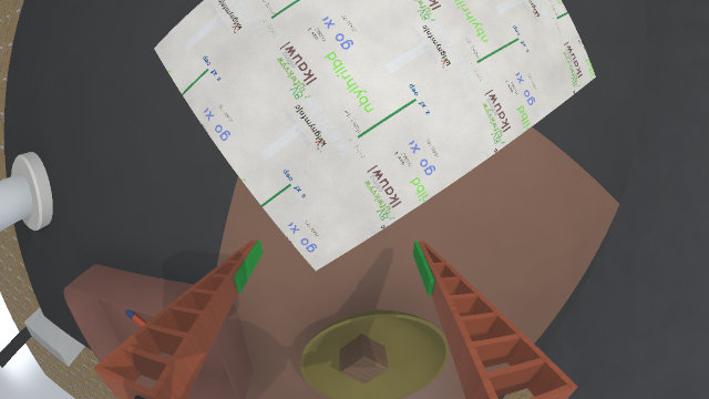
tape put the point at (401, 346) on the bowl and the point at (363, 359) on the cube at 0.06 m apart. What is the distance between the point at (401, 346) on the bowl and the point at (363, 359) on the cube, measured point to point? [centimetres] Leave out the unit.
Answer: 6
